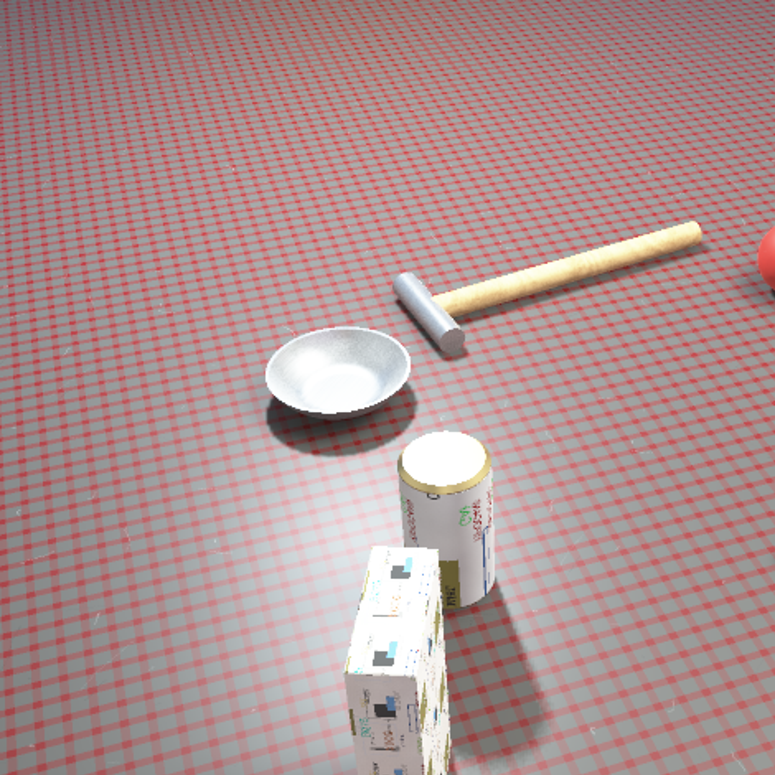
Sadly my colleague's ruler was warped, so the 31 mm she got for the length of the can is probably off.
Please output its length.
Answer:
131 mm
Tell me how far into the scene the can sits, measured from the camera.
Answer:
881 mm
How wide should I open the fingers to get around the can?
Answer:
63 mm
